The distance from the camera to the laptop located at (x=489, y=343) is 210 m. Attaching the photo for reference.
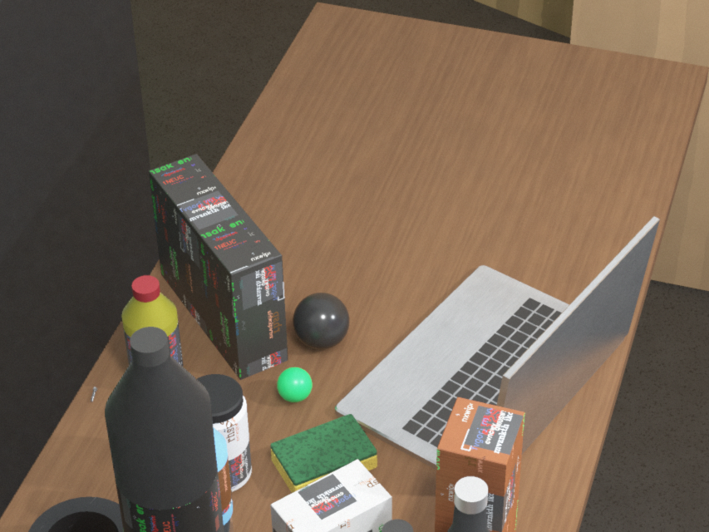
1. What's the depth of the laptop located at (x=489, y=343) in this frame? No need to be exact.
About 2 m, going by the photo. Is 210 m a typo?
